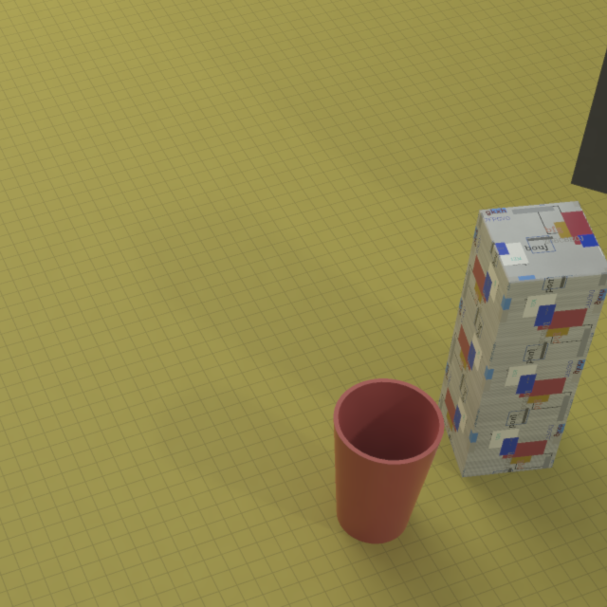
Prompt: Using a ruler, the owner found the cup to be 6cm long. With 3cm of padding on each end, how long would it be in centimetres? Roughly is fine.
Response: 12cm

